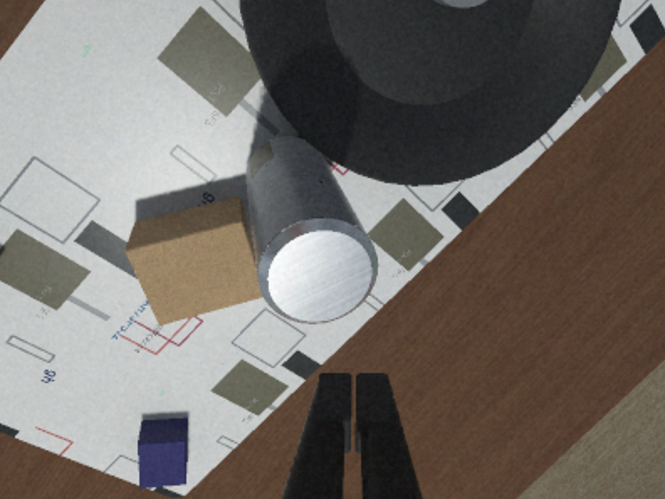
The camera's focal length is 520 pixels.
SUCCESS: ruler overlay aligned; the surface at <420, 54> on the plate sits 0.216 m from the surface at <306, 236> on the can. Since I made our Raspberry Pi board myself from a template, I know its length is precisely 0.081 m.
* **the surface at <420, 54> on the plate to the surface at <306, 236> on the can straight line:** 0.216 m.
